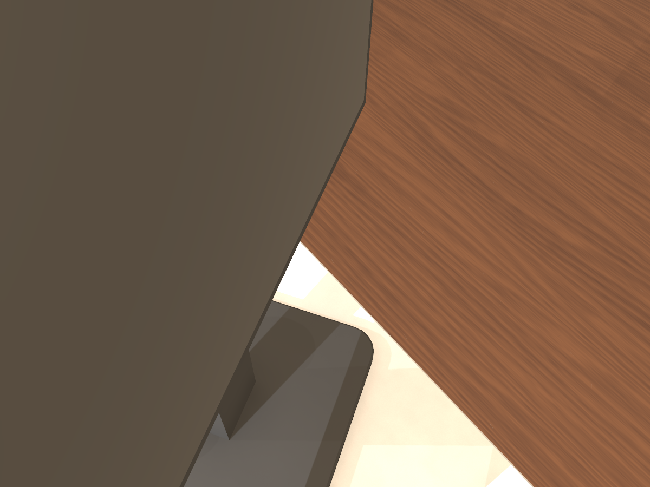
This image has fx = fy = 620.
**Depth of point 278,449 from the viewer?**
Point 278,449 sits about 0.509 meters away.

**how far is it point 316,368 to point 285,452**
Roughly 0.078 meters.

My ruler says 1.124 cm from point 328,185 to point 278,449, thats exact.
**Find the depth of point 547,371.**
Close to 1.293 meters.

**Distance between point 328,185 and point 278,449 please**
About 1.124 meters, going by the photo. Is 1.124 cm a typo?

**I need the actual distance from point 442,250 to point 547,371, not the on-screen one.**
Somewhere around 0.362 meters.

